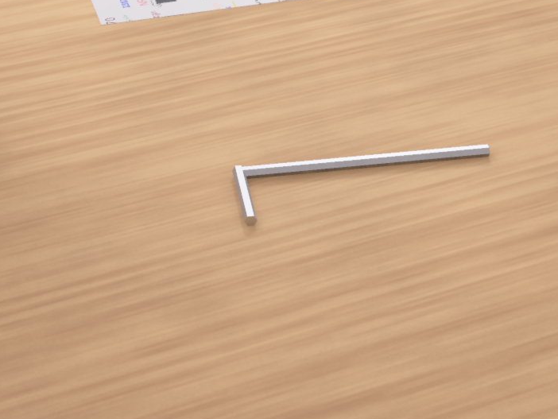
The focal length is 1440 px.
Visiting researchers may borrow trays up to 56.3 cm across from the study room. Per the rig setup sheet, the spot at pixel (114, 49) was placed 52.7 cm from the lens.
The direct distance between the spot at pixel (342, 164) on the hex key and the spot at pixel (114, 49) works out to 12.1 cm.
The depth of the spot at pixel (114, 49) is 52.7 cm.
